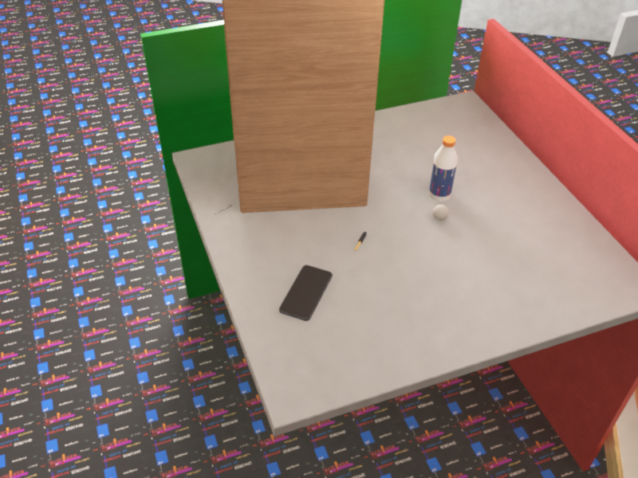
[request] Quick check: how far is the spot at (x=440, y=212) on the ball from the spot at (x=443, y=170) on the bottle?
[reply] ~0.3 feet
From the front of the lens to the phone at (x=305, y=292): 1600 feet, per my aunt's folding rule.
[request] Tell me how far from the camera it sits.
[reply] I think there's been a mix-up: it looks like 5.1 feet, not 1600 feet.
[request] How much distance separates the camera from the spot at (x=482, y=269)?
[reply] ~5.3 feet
